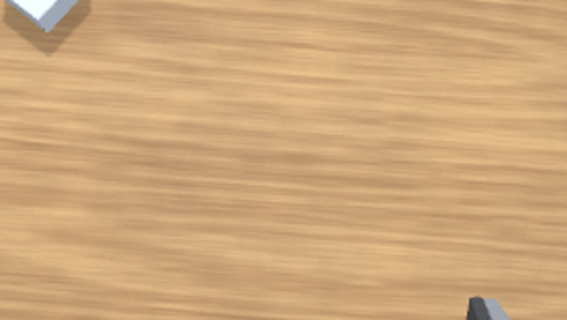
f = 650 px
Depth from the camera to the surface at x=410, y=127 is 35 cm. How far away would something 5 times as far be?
That would be 175 cm.
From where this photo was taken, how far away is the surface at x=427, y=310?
The z-distance from the camera to the surface at x=427, y=310 is 33 cm.
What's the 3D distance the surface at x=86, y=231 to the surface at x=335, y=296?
Taking depth into account, the surface at x=86, y=231 and the surface at x=335, y=296 are 13 cm apart.
